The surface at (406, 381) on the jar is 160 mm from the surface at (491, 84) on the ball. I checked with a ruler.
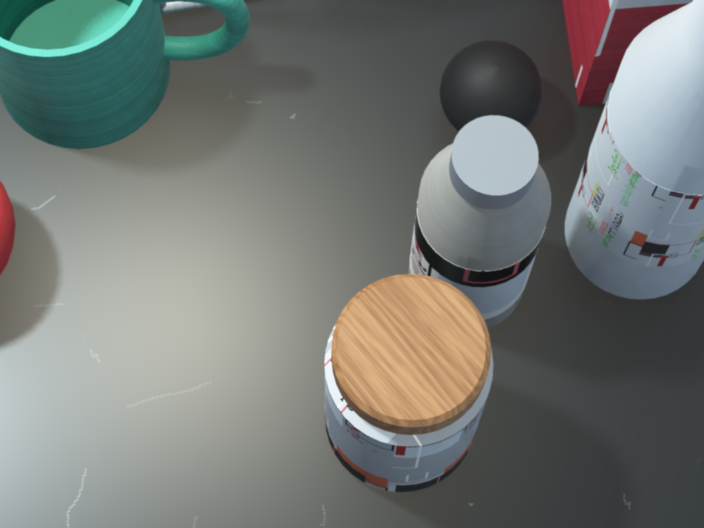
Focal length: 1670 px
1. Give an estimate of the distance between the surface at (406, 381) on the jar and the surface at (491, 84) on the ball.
160 mm
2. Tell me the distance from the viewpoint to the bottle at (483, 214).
About 590 mm
